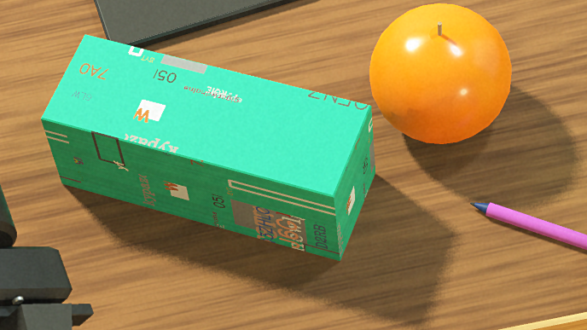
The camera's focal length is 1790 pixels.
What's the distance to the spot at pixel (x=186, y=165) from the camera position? ~101.6 centimeters
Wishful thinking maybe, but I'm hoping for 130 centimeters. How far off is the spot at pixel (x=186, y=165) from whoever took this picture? ~101.6 centimeters
